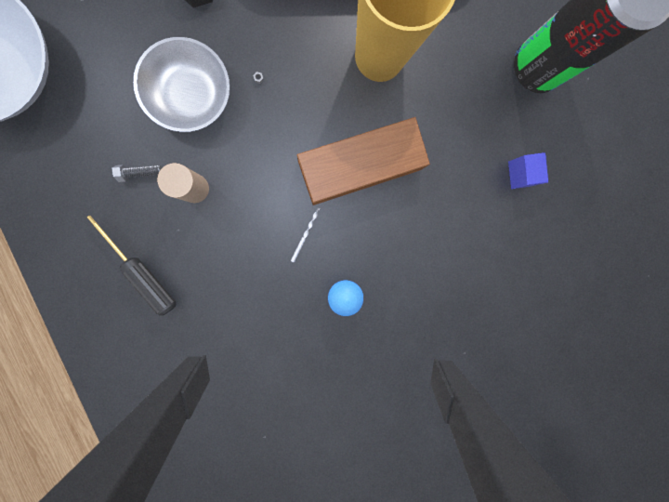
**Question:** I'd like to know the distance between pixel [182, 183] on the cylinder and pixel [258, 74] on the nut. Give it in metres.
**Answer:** 0.153 metres

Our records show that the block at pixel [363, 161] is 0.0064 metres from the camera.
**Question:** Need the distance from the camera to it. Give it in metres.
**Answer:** Roughly 0.328 metres. The 0.0064 metres figure must have the wrong number or unit.

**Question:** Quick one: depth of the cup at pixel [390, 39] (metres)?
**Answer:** 0.267 metres

